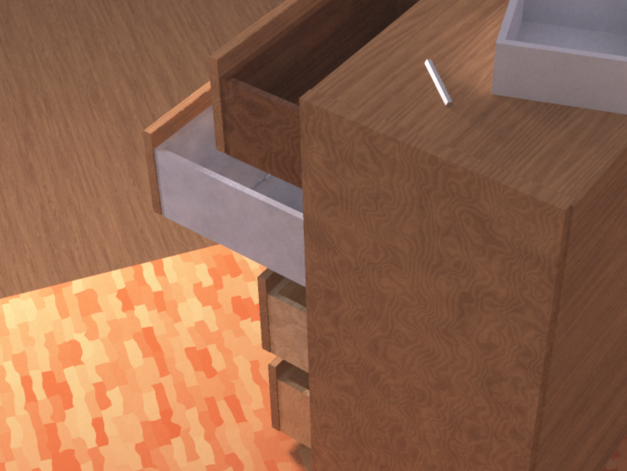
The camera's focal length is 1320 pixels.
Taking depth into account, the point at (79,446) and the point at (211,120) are 0.47 m apart.
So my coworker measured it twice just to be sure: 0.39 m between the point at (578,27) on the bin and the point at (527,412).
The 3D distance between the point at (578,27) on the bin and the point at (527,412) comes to 0.39 m.
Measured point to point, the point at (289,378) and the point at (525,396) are 0.41 m apart.
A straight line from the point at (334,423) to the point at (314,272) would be 0.23 m long.
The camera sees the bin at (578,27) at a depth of 1.33 m.
